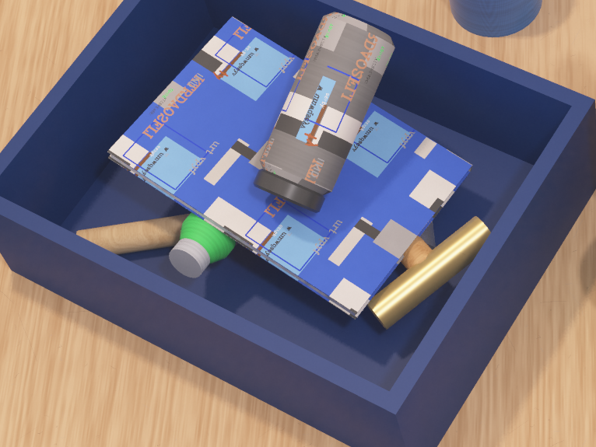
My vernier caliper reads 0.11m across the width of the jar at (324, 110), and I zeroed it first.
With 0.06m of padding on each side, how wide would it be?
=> 0.23m
